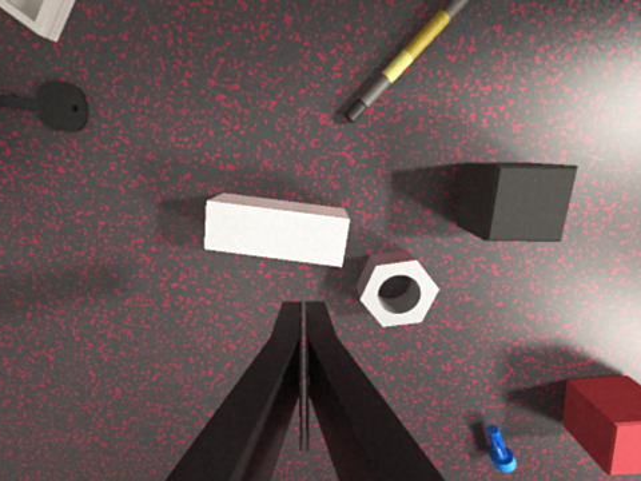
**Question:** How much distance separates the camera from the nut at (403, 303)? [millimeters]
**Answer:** around 202 millimeters

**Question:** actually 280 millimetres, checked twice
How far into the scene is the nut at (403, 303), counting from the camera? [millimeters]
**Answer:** 280 millimeters

